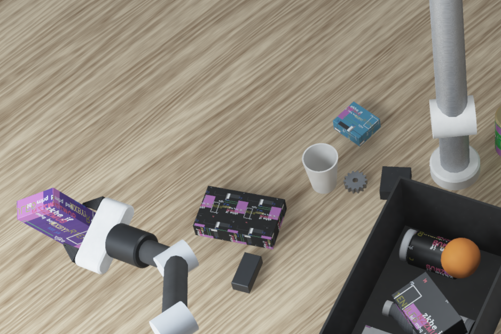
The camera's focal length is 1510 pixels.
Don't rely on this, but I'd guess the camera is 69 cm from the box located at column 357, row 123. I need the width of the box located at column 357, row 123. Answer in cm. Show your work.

Depth ≈ 320.3 cm
Edge pixels: (340, 112), (372, 134)
Size in pixels = √((372 - 340)² + (134 - 112)²) = 39 px
Real size = depth × size in pixels / focal length = 320.3 × 39 / 1510 = 8.3 cm
